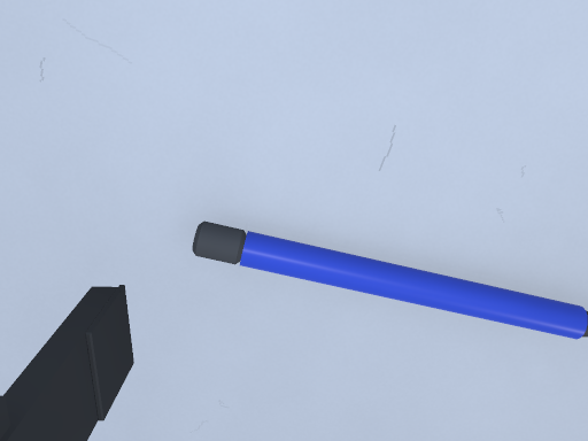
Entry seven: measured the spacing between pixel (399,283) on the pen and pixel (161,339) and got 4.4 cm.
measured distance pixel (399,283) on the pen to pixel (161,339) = 4.4 cm
